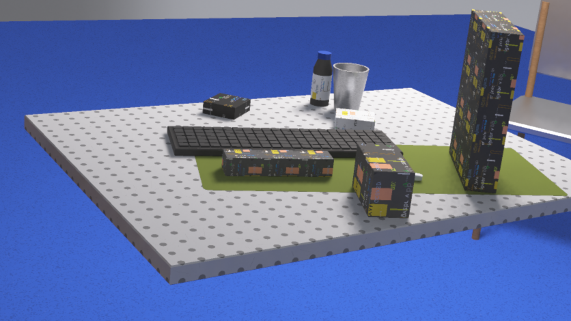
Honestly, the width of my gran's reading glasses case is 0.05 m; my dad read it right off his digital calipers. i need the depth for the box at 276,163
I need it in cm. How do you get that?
Real size ≈ 4.5 cm
Edges: (277, 150), (277, 175)
Size in the image = 175 - 150 = 25 px
Focal length ≈ 920 px
Distance = focal length * real size / size in the image = 920 * 4.5 / 25 = 165.6 cm
